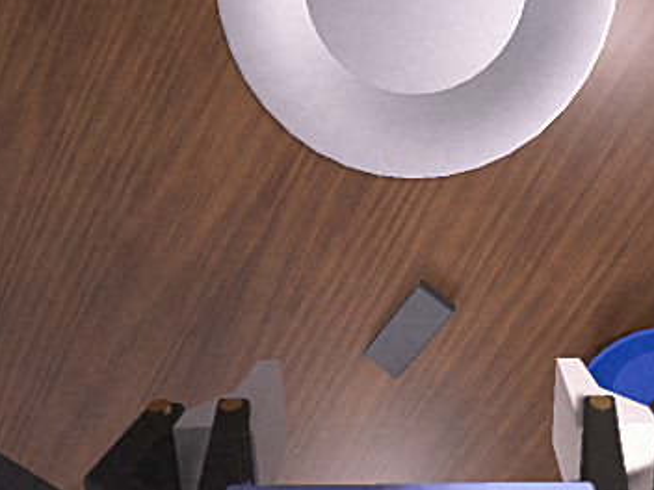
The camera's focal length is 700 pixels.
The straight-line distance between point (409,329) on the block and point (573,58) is 20.5 centimetres.
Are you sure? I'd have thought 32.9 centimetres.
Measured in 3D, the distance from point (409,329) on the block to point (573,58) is 20.5 centimetres.
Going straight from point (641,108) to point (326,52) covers 20.4 centimetres.
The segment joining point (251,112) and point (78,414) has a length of 28.1 centimetres.
